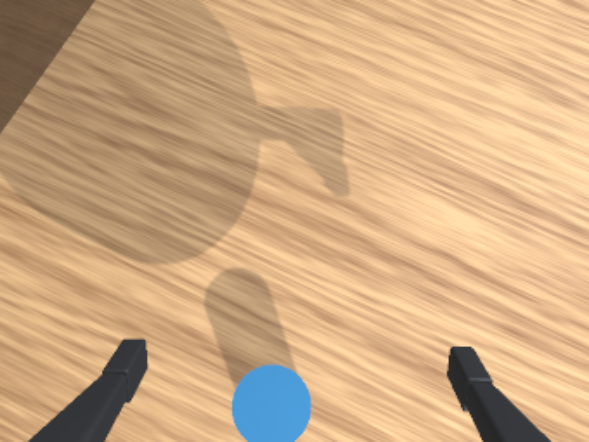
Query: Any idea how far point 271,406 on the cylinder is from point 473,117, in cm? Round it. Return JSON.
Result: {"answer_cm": 18}
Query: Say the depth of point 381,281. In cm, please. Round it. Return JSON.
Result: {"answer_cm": 25}
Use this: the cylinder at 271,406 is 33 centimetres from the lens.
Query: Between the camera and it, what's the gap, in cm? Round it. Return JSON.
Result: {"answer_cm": 33}
